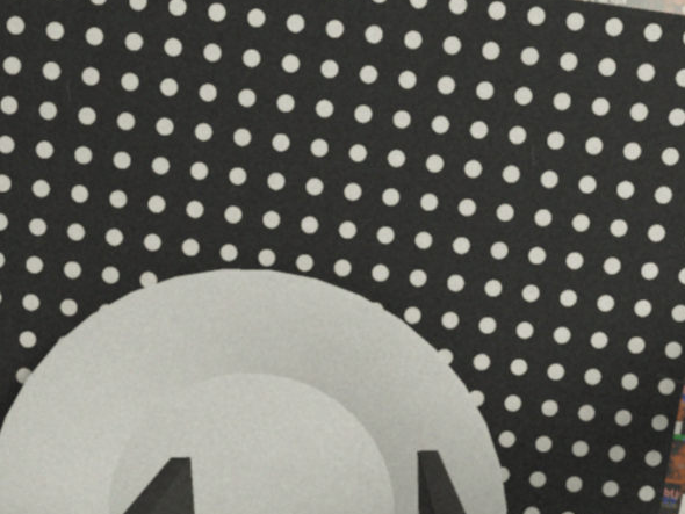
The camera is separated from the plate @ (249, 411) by 25 cm.
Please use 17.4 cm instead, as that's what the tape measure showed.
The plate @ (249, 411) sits 17.4 cm from the camera.
